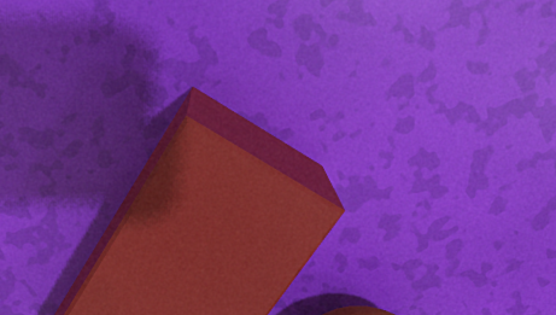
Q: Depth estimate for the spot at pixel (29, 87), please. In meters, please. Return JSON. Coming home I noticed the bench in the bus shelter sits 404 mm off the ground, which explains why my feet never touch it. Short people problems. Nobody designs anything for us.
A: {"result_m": 0.134}
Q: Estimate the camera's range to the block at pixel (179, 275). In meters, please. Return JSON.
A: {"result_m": 0.119}
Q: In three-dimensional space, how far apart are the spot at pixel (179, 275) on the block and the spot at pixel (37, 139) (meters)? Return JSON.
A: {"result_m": 0.051}
